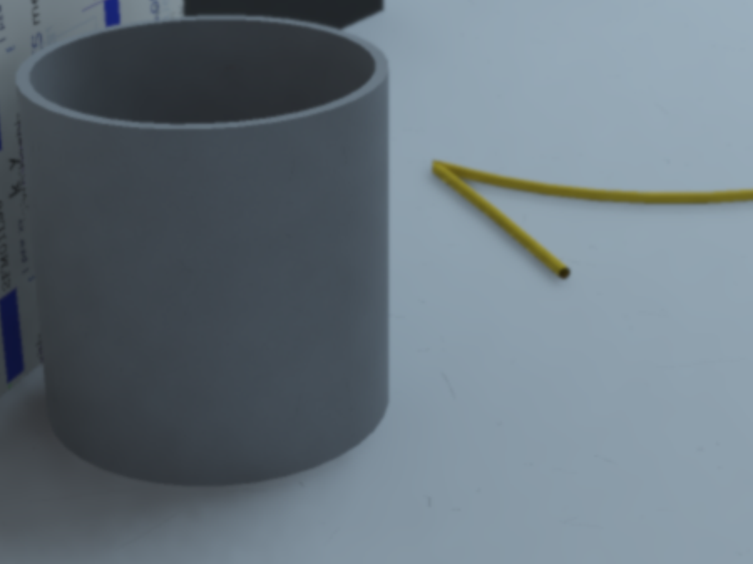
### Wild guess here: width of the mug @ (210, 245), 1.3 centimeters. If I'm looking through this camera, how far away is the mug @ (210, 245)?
Roughly 35.8 centimeters.

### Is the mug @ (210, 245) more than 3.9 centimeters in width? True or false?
True

